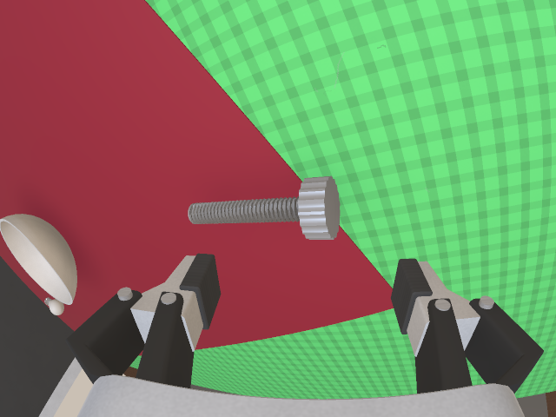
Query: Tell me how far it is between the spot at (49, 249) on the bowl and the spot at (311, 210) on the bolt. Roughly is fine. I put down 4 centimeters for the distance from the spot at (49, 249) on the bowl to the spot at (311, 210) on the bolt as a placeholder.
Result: 27 centimeters
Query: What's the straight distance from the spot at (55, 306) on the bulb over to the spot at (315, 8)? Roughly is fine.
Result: 58 centimeters
